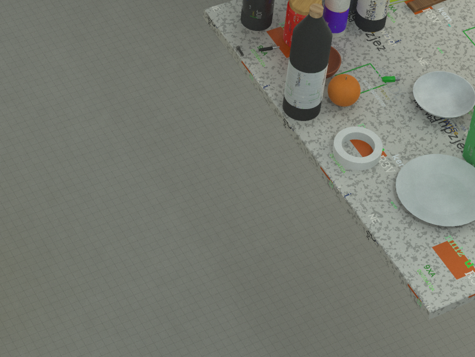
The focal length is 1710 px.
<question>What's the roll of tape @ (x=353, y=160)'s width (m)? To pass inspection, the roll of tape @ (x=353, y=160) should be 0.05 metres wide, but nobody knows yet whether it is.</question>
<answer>approx. 0.11 metres</answer>
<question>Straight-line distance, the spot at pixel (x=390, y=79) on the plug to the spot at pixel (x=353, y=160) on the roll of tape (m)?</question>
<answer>approx. 0.29 metres</answer>
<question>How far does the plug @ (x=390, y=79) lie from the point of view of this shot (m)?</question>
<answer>approx. 4.01 metres</answer>
